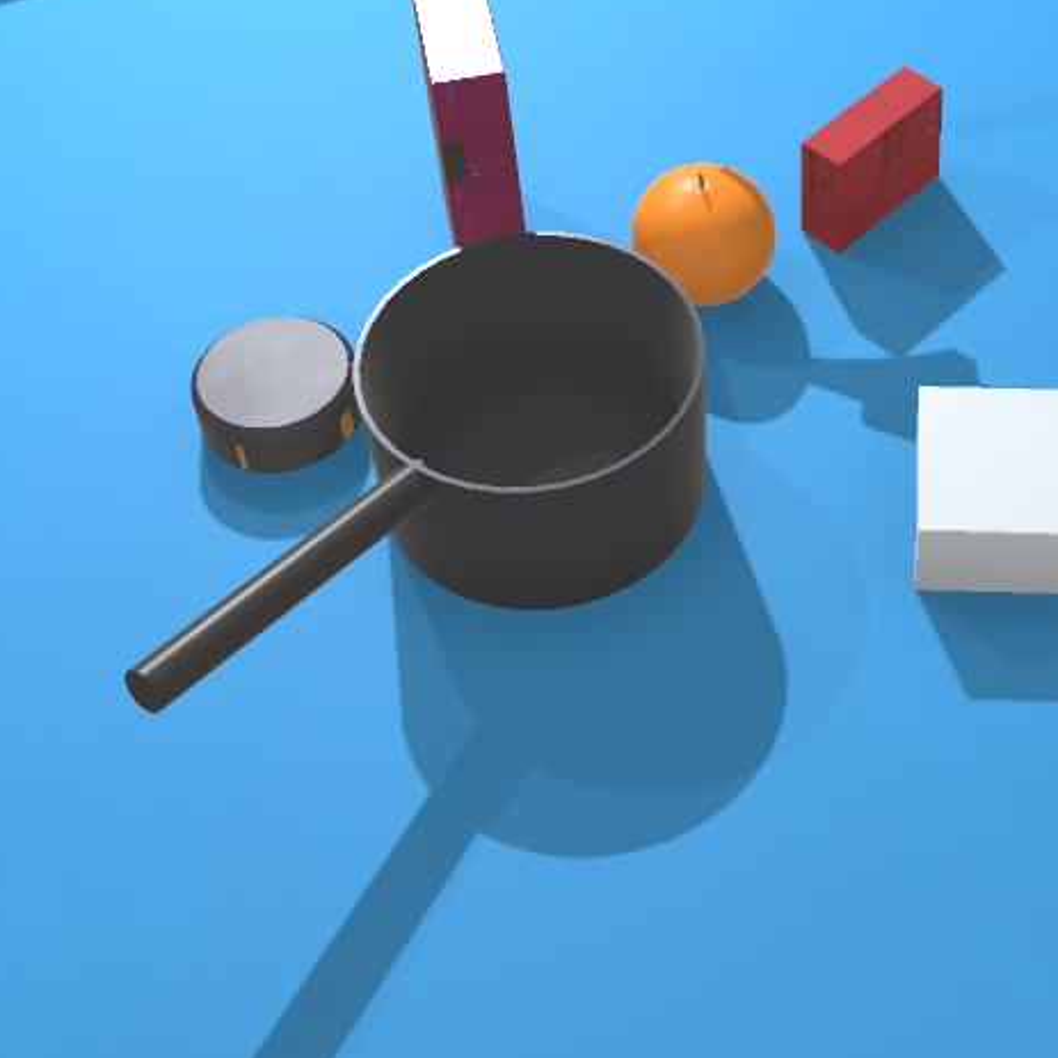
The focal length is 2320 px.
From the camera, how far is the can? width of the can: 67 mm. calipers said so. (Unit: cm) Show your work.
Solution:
True size ≈ 6.7 cm (from the question)
Opposite edges: (192, 403), (353, 386)
Size in pixels = sqrt((353 - 192)^2 + (403 - 386)^2) = 162 px
Distance = focal length * true size / size in pixels = 2320 * 6.7 / 162 = 96.0 cm
